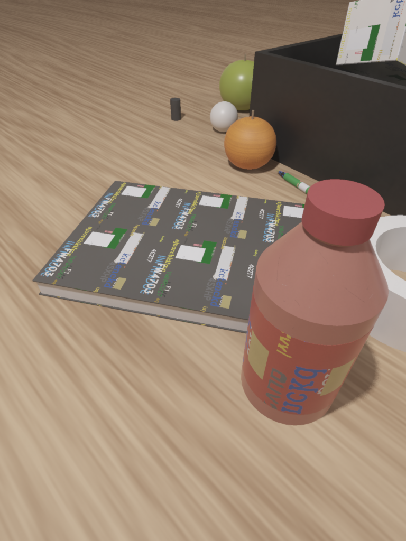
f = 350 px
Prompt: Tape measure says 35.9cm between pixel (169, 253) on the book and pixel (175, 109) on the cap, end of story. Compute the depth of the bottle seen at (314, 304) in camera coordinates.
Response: 15.1cm

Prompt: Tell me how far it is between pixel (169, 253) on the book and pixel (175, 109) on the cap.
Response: 35.9cm

